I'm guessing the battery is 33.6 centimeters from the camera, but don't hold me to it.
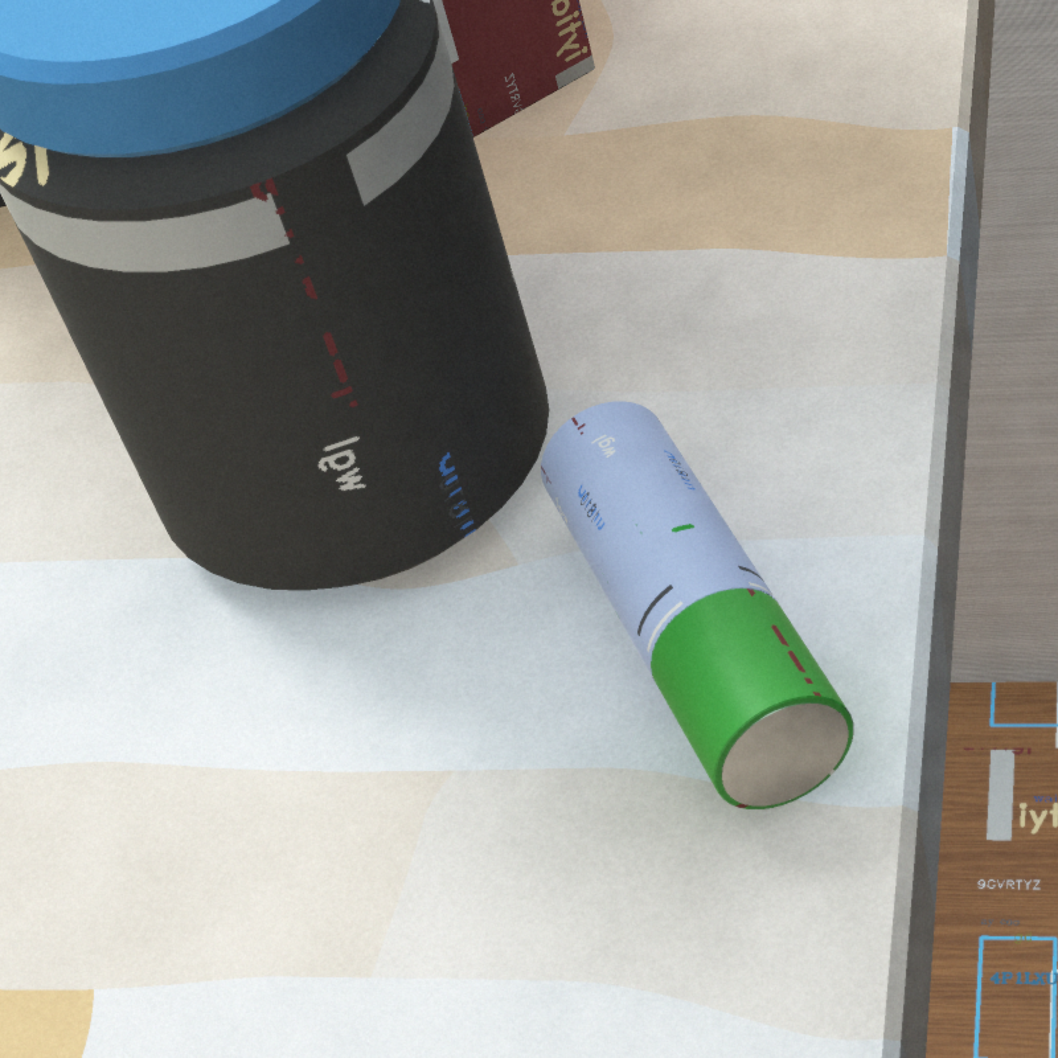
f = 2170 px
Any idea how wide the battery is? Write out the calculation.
Depth ≈ 31.0 cm
Edges: (633, 642), (751, 565)
Span in the image = √((751 − 633)² + (642 − 565)²) = 141 px
Actual span = depth × span in the image / focal length = 31.0 × 141 / 2170 = 2.0 cm
